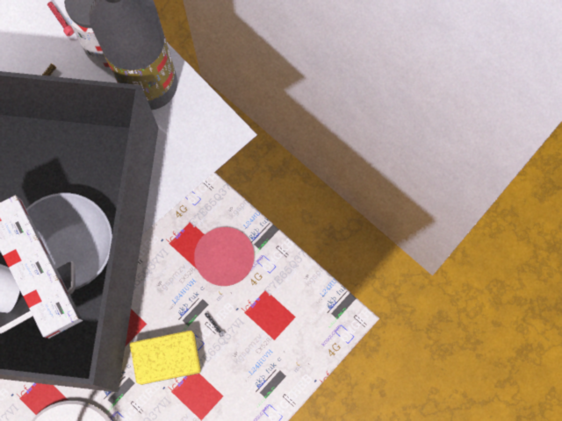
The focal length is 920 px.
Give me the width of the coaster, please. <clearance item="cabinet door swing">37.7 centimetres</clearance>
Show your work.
Depth ≈ 134.4 cm
Endpoints: (194, 256), (254, 256)
Size in pixels = 254 - 194 = 60 px
Actual size = depth * size in pixels / focal length = 134.4 * 60 / 920 = 8.8 cm
